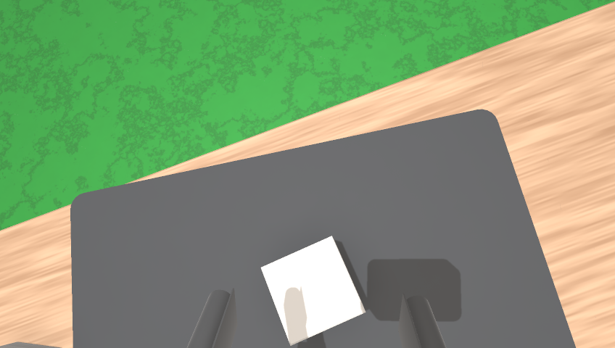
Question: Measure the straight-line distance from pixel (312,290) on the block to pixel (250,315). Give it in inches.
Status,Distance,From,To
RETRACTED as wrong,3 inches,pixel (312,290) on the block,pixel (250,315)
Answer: 4

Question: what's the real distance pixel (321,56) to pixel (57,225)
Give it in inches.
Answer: 48

